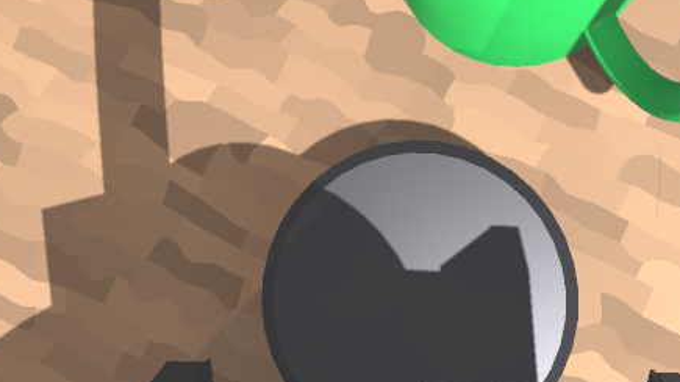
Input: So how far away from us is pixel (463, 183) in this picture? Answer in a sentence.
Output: Relative to the camera, pixel (463, 183) sits at a depth of 7.6in.
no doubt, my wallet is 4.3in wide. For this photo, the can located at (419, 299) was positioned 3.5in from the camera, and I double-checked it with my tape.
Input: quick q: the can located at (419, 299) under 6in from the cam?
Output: Yes.
